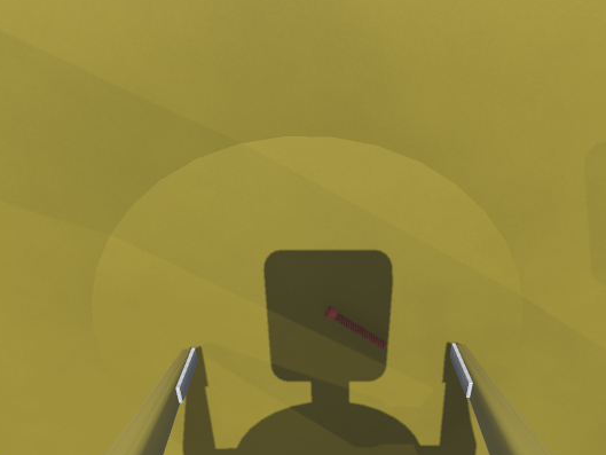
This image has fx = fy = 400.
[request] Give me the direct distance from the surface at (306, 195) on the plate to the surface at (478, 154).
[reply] Just about 5.1 cm.
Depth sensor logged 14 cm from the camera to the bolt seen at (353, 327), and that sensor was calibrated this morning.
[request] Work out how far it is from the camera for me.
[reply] No need to estimate: it's 14 cm.
